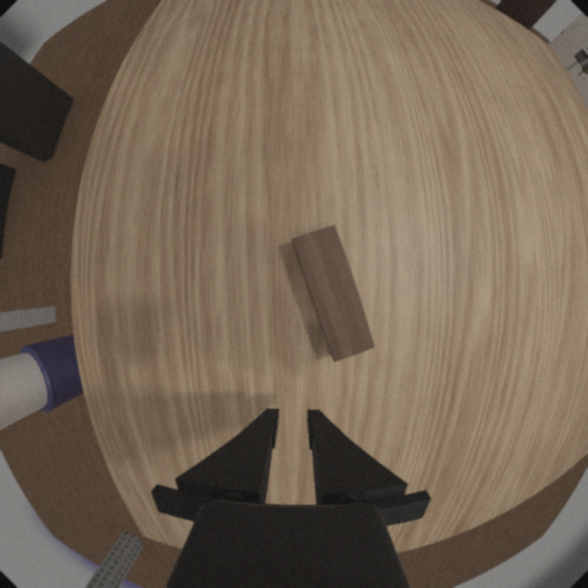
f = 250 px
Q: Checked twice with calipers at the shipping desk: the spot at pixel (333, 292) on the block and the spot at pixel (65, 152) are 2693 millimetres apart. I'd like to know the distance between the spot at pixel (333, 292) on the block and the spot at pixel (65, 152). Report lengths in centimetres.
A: The answer is 269.3 centimetres.
